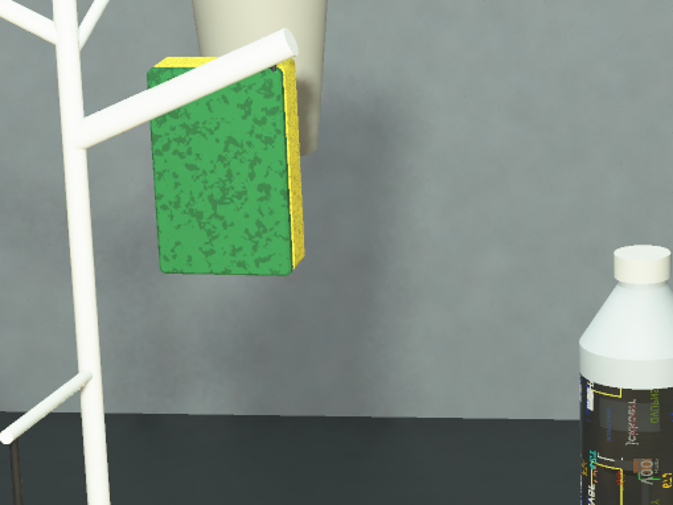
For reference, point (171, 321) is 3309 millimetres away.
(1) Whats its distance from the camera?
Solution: 3309 millimetres
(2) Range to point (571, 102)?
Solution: 3156 millimetres
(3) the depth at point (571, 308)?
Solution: 3224 millimetres
